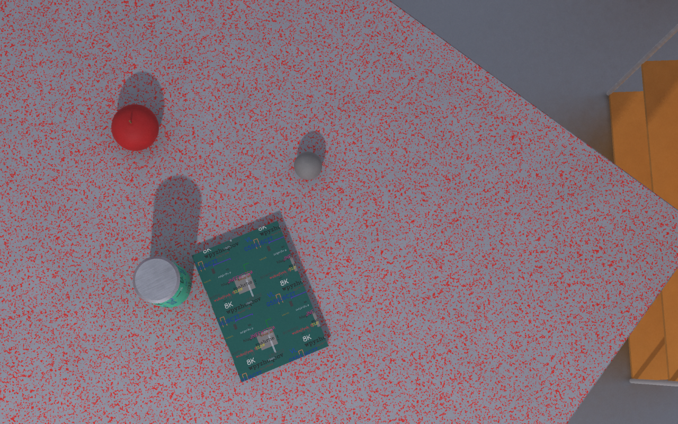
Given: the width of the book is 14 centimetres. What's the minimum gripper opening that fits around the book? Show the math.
Actual size = 14.0 cm (given)
There's nothing to calculate: the width is 14.0 cm.
